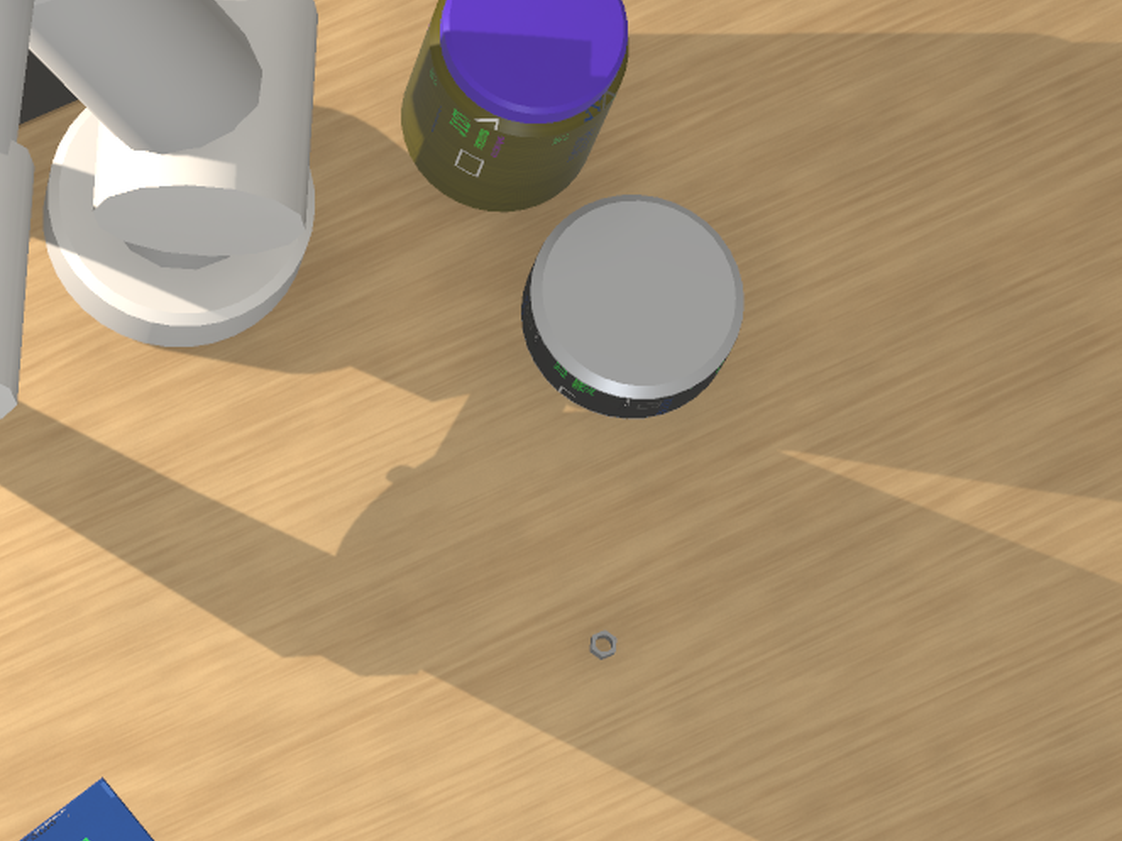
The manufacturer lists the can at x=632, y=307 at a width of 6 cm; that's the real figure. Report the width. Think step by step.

Actual size ≈ 6.0 cm (your figure)
So the width is 6.0 cm.
